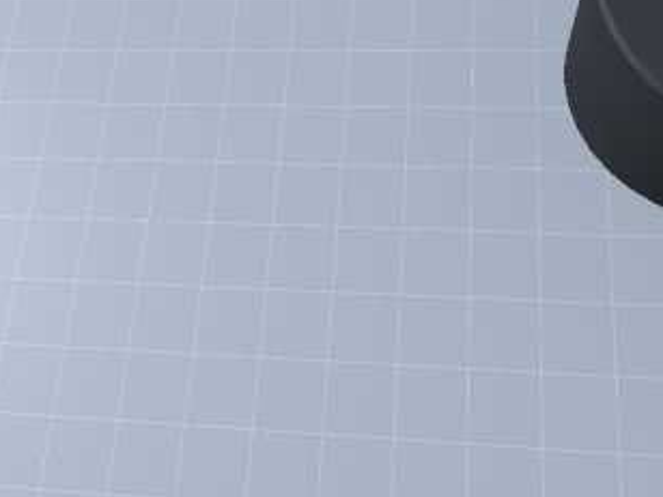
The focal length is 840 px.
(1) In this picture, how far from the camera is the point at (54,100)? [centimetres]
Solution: The depth is 15.4 centimeters.
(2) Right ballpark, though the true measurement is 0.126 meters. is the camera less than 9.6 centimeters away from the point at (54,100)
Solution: no
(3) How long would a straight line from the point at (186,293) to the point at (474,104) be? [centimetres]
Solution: It comes to 4.8 centimeters.
